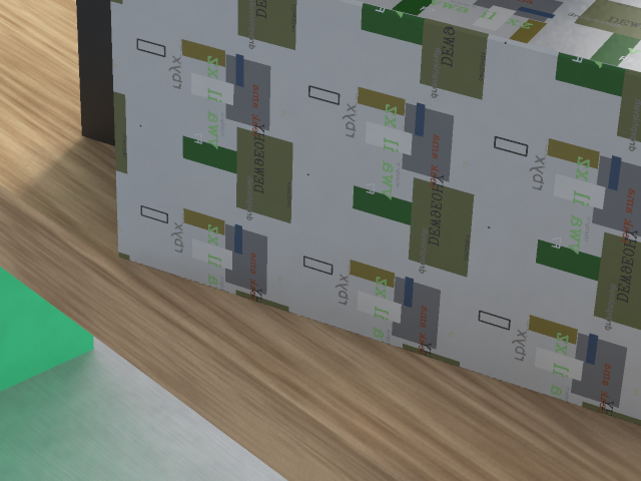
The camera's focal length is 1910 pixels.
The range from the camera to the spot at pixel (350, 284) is 499 millimeters.
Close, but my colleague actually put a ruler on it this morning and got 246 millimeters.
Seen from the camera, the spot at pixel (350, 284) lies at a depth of 246 millimeters.
